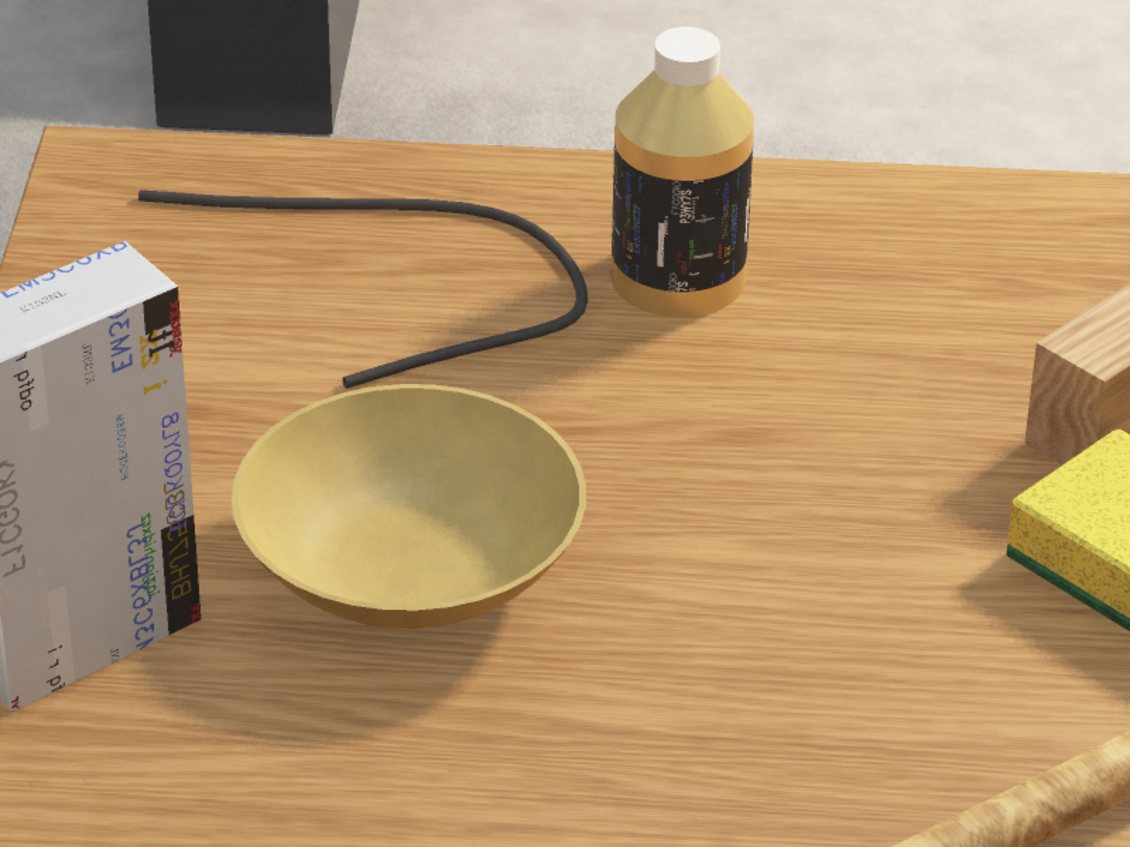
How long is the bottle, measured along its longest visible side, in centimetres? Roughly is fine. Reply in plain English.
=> Approximately 14 centimeters.
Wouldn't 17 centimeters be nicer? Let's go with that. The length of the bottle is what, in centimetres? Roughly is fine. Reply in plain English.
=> 14 centimeters or so.
